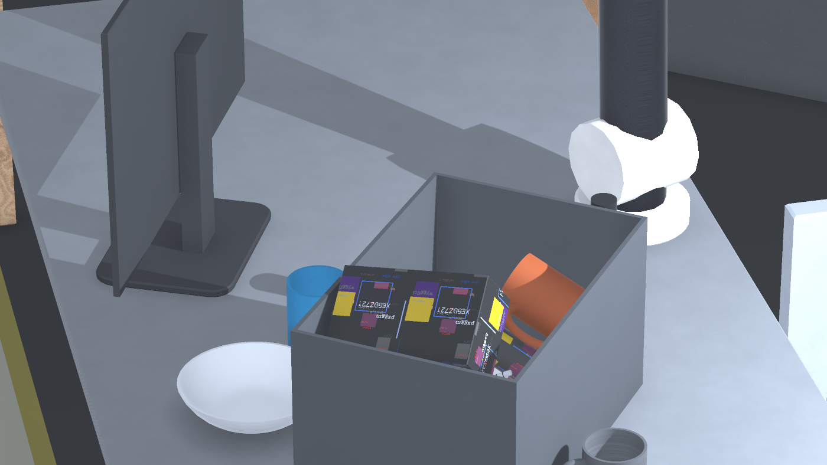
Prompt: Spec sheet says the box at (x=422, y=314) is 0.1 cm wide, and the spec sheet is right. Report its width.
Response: It looks closer to 0.1 m, so I'd double-check that 0.1 cm.

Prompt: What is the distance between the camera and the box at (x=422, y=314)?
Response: 4.15 m

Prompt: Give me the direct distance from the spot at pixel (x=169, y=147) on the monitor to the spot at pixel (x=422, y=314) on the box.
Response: 0.57 m

